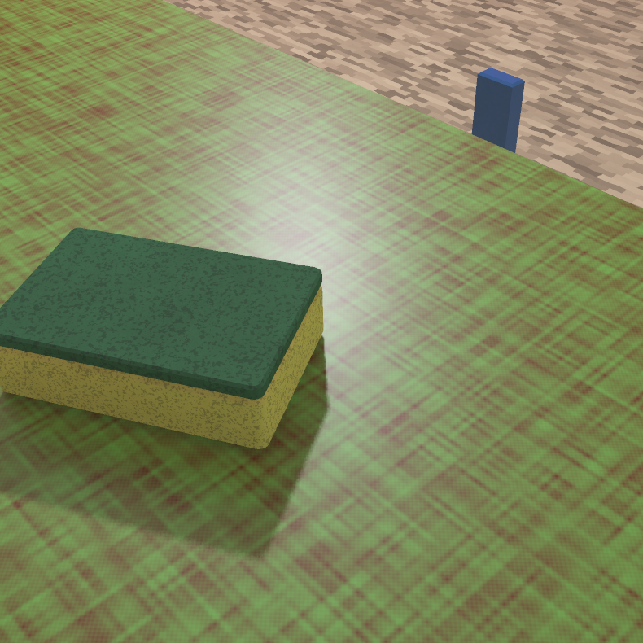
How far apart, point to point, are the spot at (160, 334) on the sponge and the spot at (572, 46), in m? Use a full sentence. Measured in 3D, the distance from the spot at (160, 334) on the sponge to the spot at (572, 46) is 2.075 metres.
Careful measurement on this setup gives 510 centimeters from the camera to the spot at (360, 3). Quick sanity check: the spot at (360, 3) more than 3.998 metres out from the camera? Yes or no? yes
